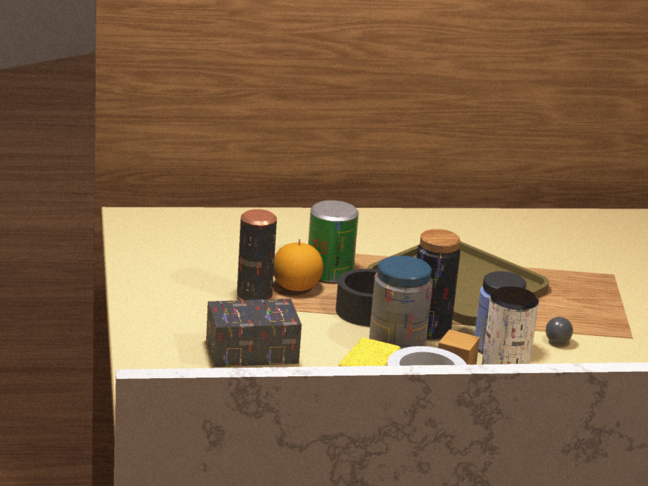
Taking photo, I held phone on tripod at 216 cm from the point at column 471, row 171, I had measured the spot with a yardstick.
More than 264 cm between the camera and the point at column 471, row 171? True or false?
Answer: false
